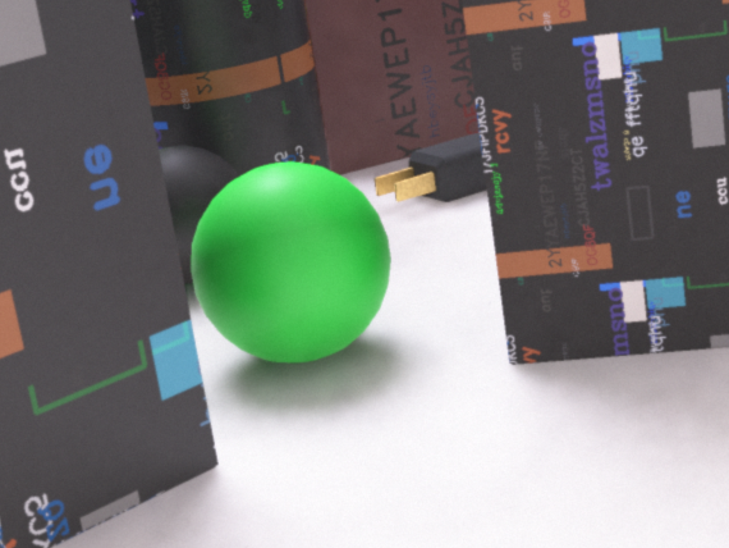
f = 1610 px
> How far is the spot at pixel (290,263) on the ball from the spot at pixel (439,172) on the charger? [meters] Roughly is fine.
0.16 metres
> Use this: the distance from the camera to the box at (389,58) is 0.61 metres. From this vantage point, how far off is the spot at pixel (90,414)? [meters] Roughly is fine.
0.34 metres
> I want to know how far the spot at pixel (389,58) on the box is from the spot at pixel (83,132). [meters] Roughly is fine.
0.29 metres
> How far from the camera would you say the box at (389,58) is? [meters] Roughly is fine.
0.61 metres
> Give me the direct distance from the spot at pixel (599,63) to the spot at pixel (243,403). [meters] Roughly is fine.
0.12 metres
